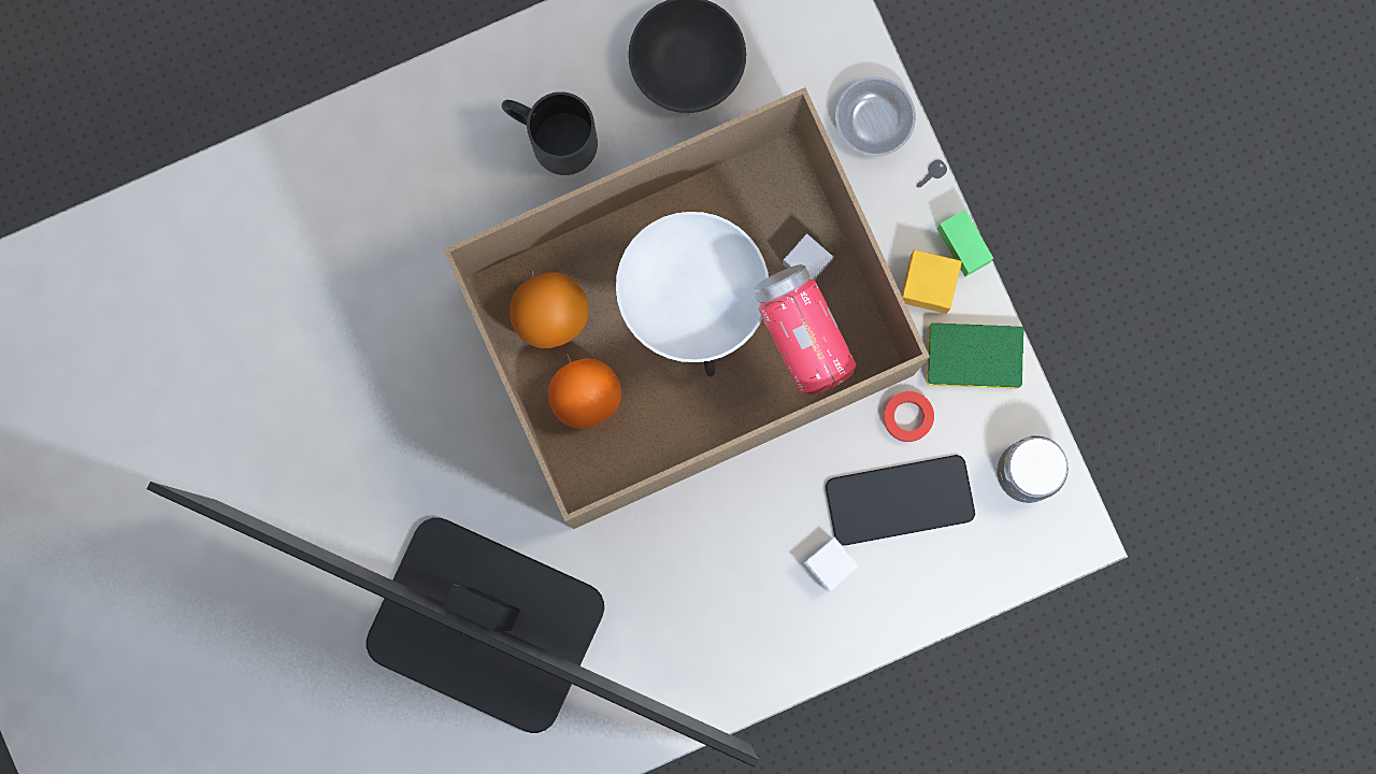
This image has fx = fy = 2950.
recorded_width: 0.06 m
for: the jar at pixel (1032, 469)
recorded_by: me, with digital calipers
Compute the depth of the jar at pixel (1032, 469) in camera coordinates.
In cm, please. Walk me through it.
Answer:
Physical size ≈ 6.0 cm (from the question)
Endpoints: (1000, 485), (1063, 454)
Apparent size = √((1063 − 1000)² + (485 − 454)²) = 70 px
Depth = focal length × physical size ÷ apparent size = 2950 × 6.0 ÷ 70 = 252.9 cm
